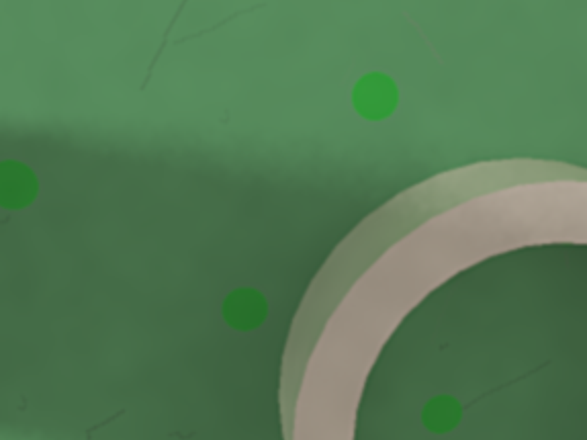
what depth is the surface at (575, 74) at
0.2 meters

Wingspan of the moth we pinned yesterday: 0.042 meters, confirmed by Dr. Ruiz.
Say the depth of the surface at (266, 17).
0.191 meters

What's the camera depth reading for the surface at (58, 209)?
0.195 meters

